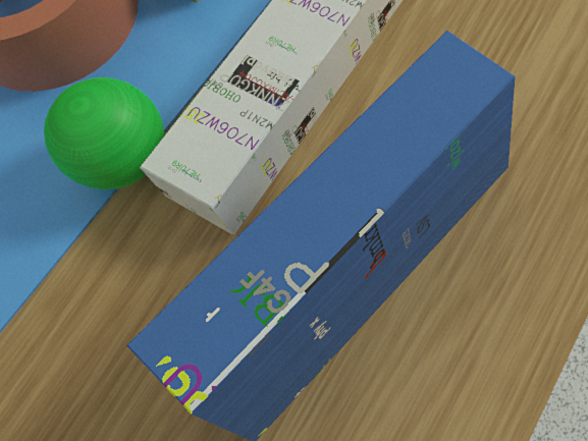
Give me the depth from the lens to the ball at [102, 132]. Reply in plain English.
It's about 36.3 centimetres away.
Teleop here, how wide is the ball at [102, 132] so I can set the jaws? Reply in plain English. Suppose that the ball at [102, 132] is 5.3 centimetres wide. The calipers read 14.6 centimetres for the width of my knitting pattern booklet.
5.3 centimetres wide.
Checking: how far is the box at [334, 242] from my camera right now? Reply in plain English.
Depth: 31.1 centimetres.
